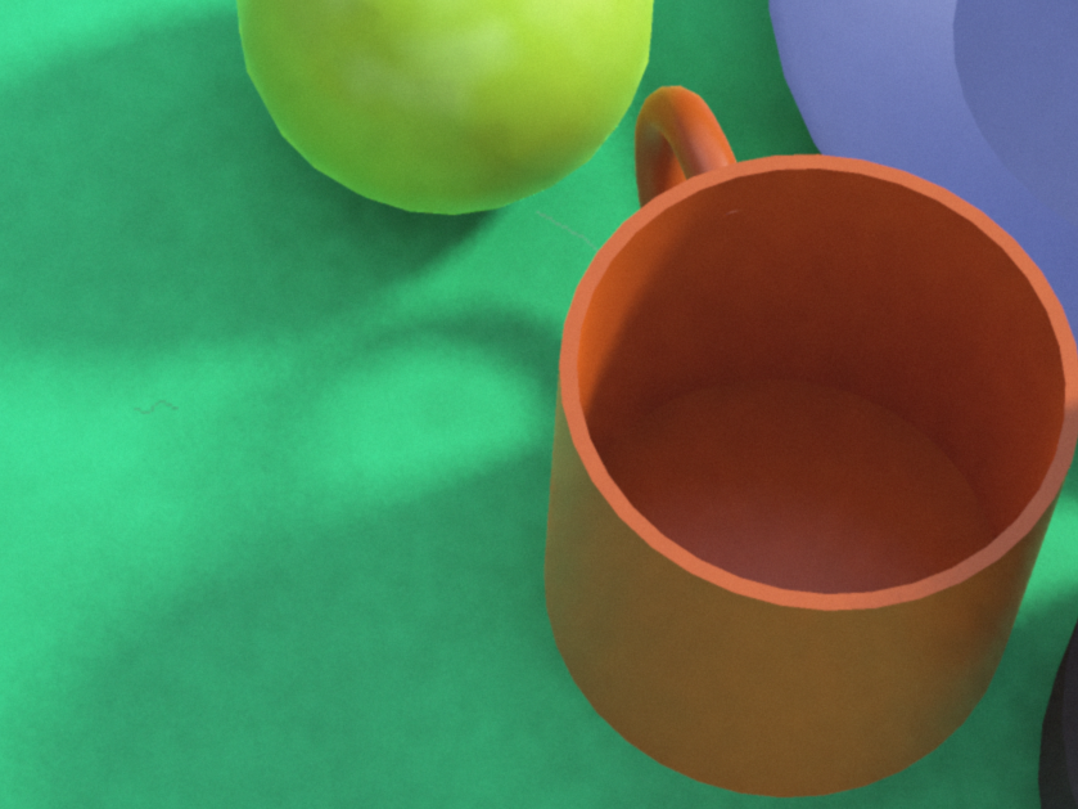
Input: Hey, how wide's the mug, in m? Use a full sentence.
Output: The span of the mug from edge to edge is 0.088 m.
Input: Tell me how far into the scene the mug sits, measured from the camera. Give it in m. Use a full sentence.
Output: Relative to the camera, the mug sits at a depth of 0.657 m.
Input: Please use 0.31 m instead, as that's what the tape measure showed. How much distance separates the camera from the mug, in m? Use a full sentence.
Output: Measured from the camera, the mug is 0.31 m away.
